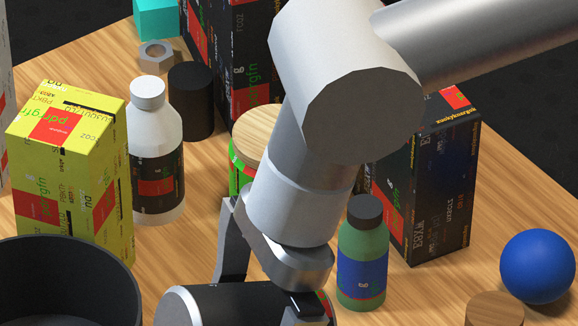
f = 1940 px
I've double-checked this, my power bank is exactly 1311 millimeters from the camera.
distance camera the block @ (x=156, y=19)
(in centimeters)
around 190.1 cm
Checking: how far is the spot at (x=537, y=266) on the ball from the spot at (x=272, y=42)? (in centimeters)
around 47.6 cm
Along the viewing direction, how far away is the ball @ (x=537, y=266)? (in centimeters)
around 161.6 cm
